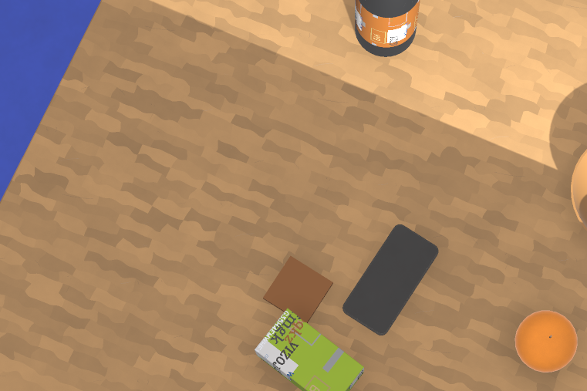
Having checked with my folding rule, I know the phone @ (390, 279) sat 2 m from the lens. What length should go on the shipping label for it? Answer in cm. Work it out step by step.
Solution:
Distance ≈ 200.0 cm (as stated)
Edge pixels: (361, 323), (419, 235)
Apparent size = √((419 − 361)² + (323 − 235)²) = 105 px
Focal length ≈ 1450 px
Real size = distance × apparent size / focal length = 200.0 × 105 / 1450 = 14.5 cm
